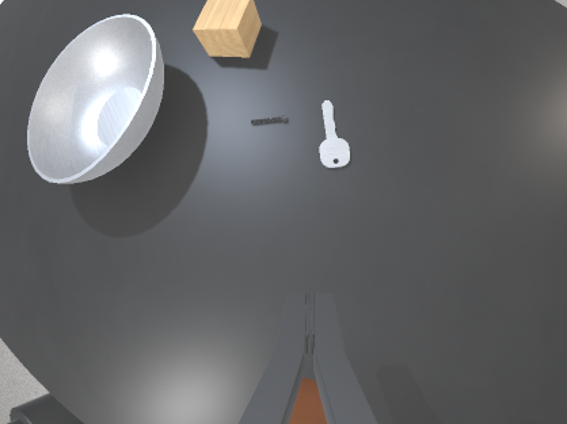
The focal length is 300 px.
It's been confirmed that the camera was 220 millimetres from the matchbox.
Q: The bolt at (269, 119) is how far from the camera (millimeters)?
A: 214
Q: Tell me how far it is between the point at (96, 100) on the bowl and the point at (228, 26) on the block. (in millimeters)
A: 157
